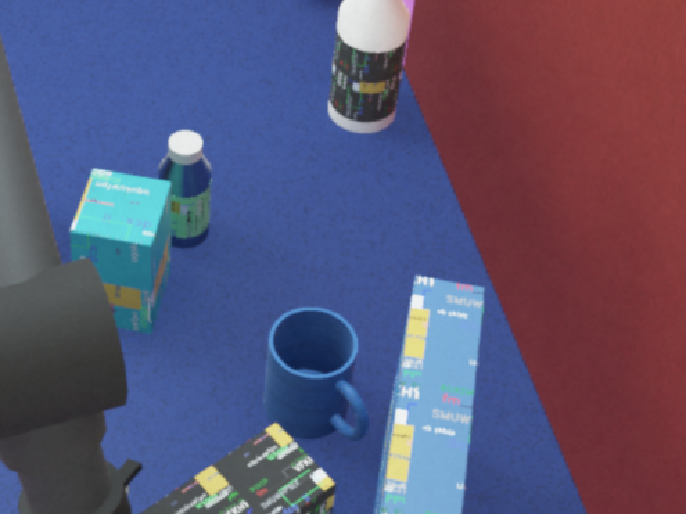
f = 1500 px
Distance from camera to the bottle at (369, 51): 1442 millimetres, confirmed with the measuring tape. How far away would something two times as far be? 2884 millimetres
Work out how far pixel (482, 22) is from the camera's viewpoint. About 2007 millimetres
